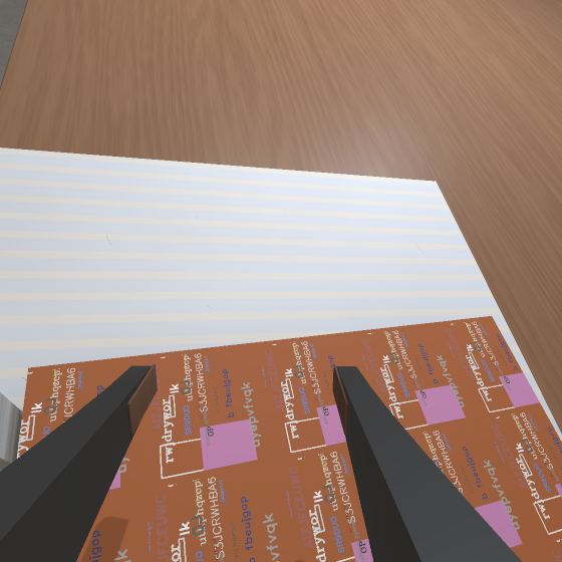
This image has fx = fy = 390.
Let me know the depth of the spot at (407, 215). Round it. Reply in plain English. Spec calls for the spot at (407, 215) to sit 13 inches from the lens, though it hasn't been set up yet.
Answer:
The camera is 12 inches from the spot at (407, 215).
